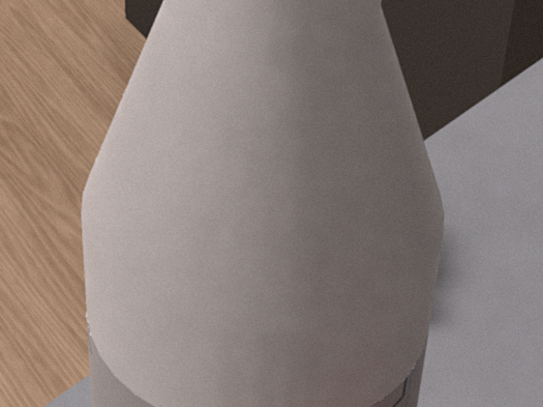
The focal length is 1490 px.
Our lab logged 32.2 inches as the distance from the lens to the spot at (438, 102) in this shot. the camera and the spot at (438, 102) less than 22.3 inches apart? no
